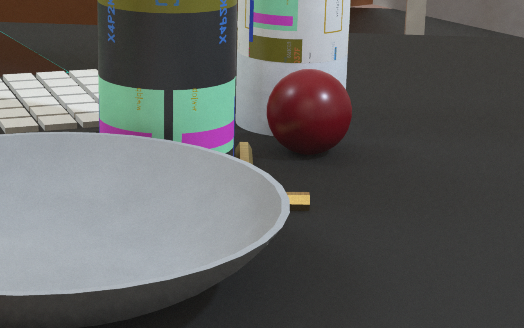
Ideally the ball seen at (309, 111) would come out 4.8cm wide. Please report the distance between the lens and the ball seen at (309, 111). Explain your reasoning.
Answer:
Physical size: about 4.2 cm
Opposite edges: (268, 99), (349, 123)
Apparent size = sqrt((349 - 268)^2 + (123 - 99)^2) = 84 px
Focal length: about 1220 px
Distance from the camera = focal length * physical size / apparent size = 1220 * 4.2 / 84 = 61.0 cm
